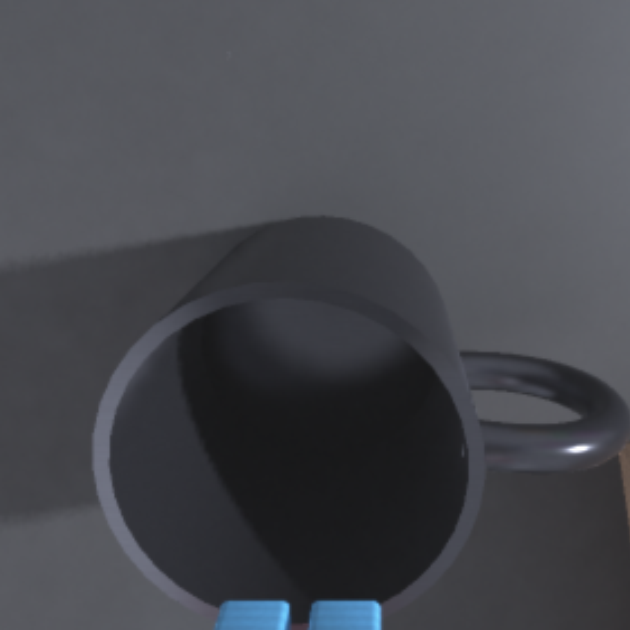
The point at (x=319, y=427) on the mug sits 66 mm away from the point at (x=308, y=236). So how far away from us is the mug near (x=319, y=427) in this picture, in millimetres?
215 mm

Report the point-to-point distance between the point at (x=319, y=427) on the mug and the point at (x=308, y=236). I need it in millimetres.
66 mm

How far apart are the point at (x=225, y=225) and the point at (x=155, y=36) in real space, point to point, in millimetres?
50 mm

